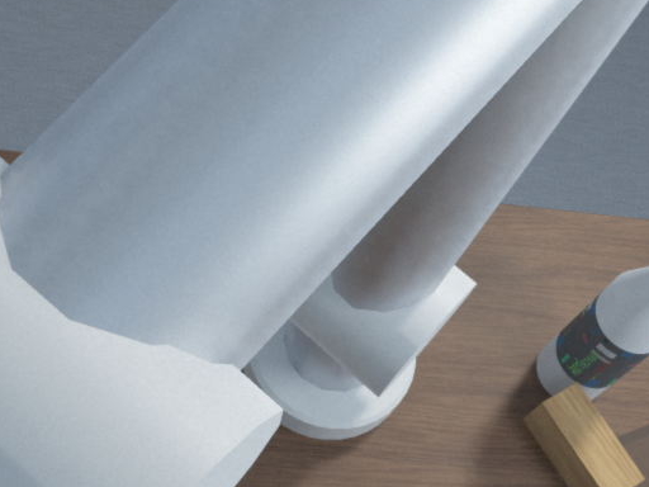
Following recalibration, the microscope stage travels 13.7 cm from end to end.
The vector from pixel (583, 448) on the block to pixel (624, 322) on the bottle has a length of 11.9 cm.
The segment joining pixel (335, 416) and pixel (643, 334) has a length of 23.8 cm.
